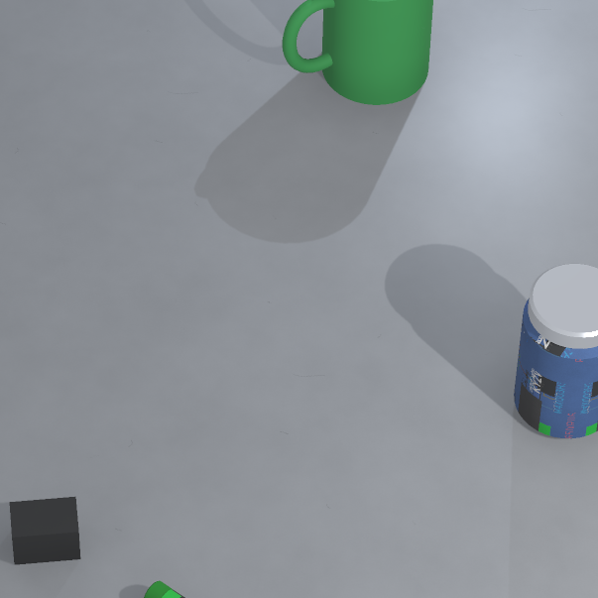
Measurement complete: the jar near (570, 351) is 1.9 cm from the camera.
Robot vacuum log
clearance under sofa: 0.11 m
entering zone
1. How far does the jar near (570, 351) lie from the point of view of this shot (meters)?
1.9 cm can't be right. It looks like about 1.87 m.
